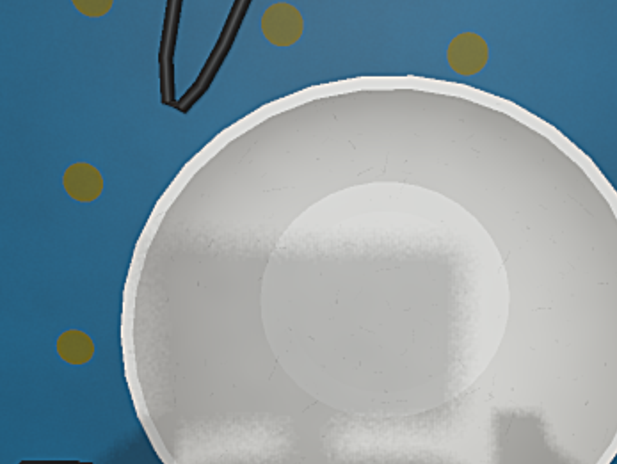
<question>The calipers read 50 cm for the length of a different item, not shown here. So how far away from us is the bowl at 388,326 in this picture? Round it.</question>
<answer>~26 cm.</answer>
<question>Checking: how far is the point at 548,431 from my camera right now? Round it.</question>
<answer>~25 cm.</answer>
